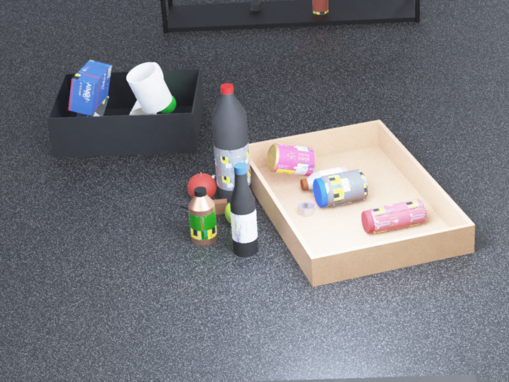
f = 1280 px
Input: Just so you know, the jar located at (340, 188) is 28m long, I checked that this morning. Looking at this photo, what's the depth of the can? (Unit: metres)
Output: Around 3.25m.
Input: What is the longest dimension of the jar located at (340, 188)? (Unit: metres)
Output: It looks closer to 0.13m, so I'd double-check that 28m.
